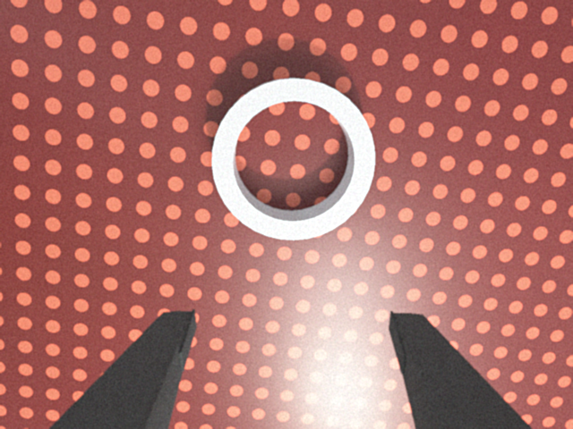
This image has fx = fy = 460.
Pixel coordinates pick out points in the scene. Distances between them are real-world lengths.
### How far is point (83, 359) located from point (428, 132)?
About 0.301 m.

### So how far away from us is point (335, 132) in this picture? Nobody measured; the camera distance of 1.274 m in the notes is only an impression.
I'd estimate 0.304 m.

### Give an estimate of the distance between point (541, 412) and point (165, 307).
About 0.317 m apart.

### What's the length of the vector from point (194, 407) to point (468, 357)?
Looks like 0.22 m.

